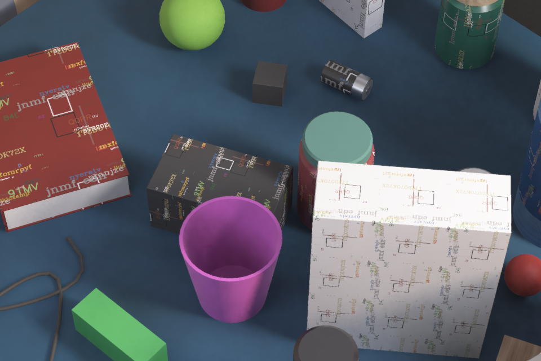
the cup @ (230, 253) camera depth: 1.304 metres.
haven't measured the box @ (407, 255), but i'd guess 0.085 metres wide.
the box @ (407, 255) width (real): 0.158 metres.
